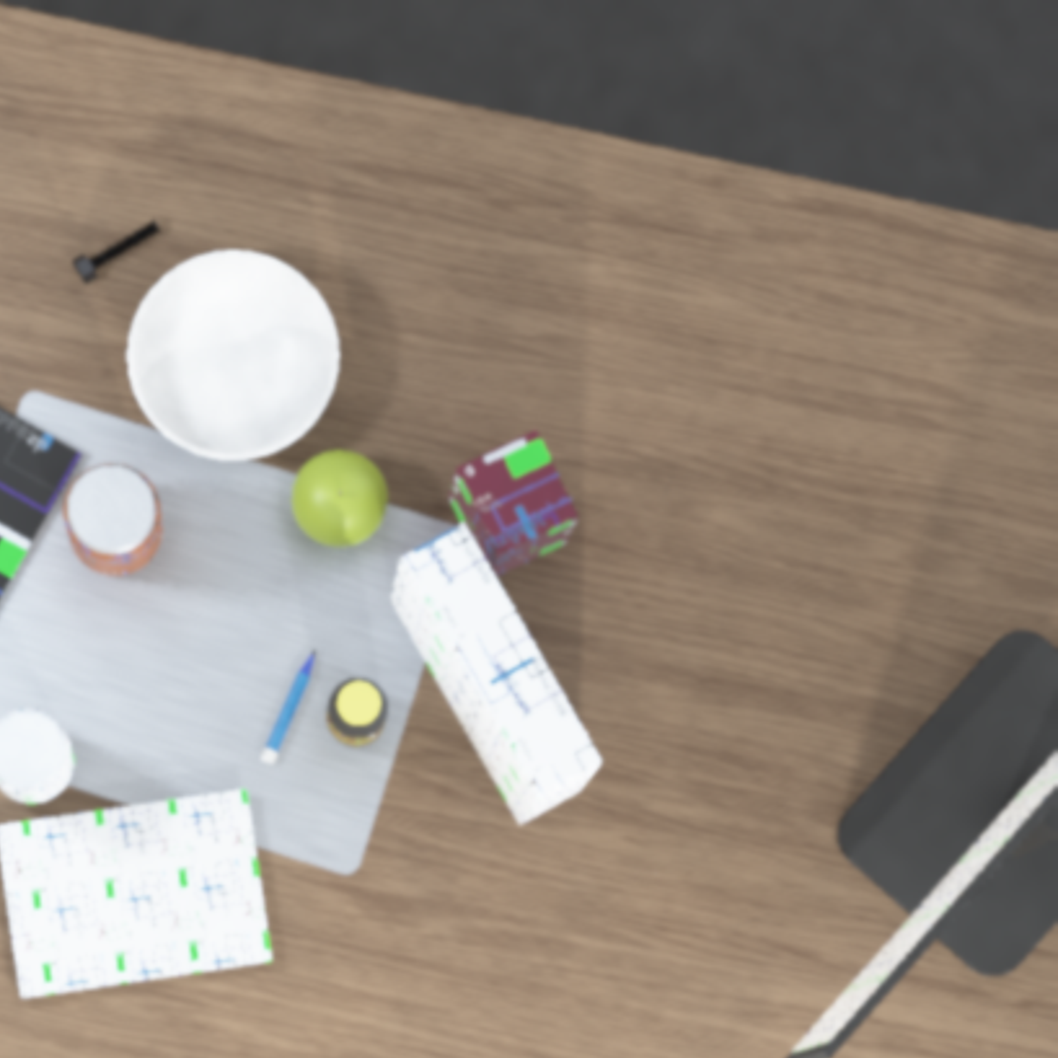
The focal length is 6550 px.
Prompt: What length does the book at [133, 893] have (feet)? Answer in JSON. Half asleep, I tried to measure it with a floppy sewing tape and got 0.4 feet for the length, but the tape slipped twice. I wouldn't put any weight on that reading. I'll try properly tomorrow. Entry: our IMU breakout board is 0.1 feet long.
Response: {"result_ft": 0.6}

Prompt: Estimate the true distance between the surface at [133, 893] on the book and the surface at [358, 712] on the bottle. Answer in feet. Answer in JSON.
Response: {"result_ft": 0.8}

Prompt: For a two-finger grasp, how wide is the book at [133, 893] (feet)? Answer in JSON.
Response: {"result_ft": 0.4}

